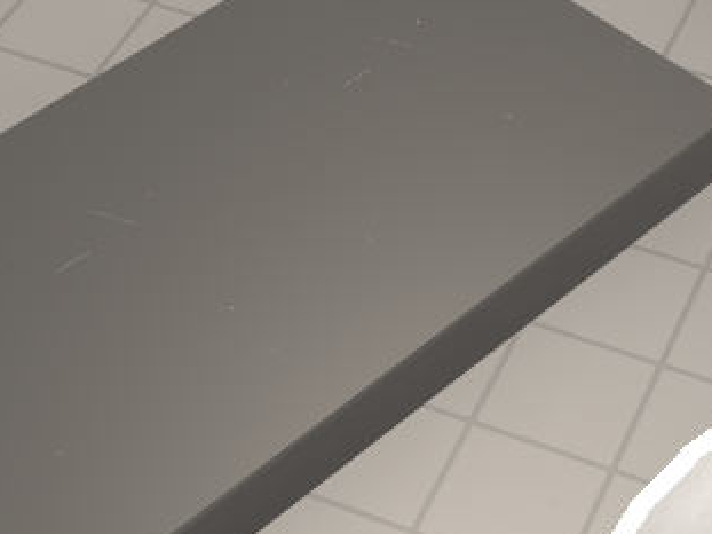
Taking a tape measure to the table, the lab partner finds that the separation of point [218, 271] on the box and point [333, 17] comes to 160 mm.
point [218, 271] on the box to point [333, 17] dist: 160 mm.
